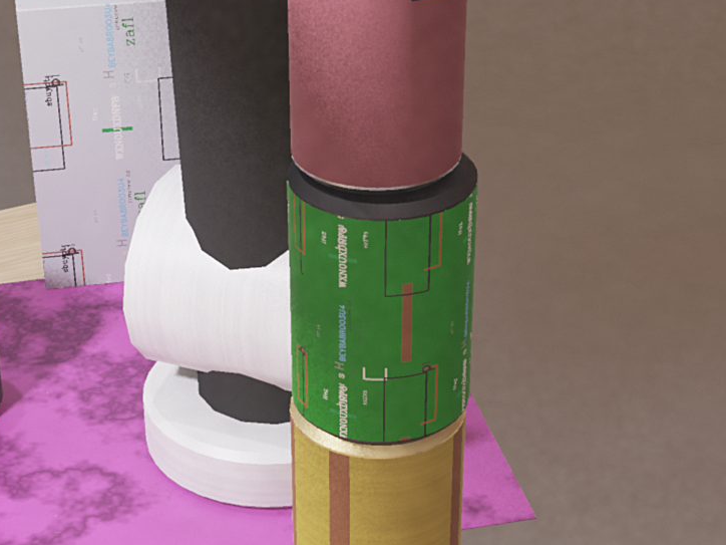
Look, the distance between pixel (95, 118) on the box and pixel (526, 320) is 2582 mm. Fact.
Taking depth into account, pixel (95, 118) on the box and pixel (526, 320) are 2582 mm apart.
